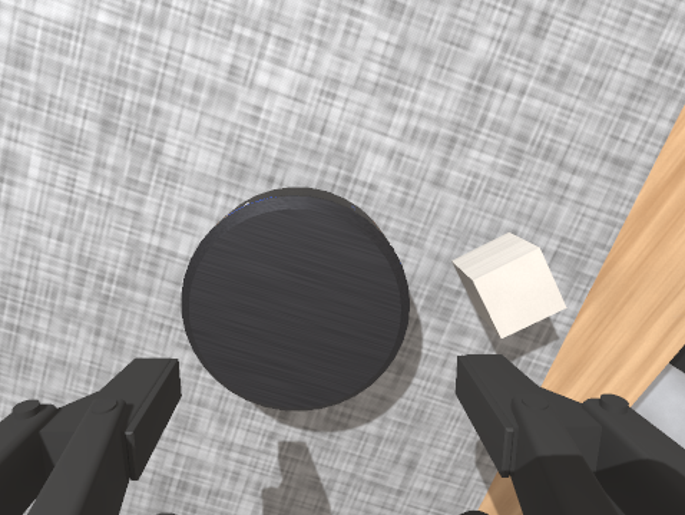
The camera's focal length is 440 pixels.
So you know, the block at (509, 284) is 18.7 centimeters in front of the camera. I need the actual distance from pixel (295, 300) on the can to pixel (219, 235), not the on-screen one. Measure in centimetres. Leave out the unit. 3.9
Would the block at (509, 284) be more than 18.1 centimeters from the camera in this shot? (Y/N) Y
